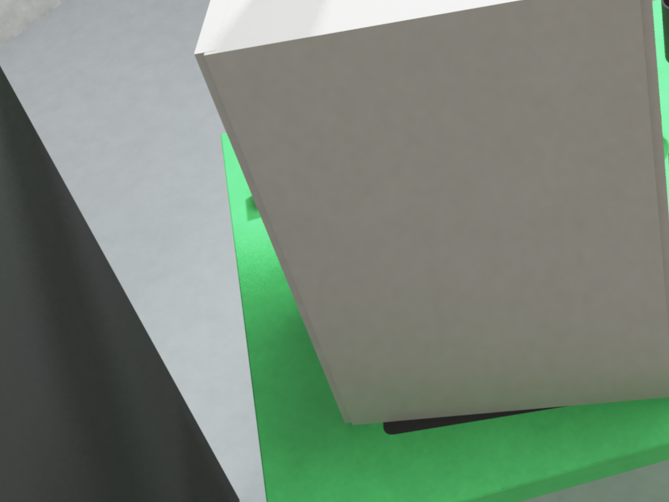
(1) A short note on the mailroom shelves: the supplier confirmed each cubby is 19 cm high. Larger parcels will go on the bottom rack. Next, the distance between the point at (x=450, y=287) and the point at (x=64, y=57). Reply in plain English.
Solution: Straight-line distance, the point at (x=450, y=287) to the point at (x=64, y=57): 301.2 cm.
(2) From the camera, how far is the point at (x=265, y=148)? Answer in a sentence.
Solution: The point at (x=265, y=148) has a depth from the camera of 97 cm.
